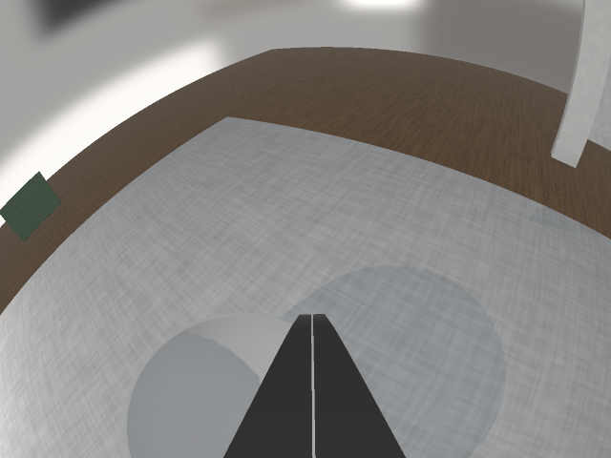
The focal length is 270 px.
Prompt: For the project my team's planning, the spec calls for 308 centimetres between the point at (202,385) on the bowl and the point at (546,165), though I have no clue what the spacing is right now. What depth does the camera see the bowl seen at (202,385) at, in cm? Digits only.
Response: 19

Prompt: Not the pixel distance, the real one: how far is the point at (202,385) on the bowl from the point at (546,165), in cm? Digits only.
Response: 204

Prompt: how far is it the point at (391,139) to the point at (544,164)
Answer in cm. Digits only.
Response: 108

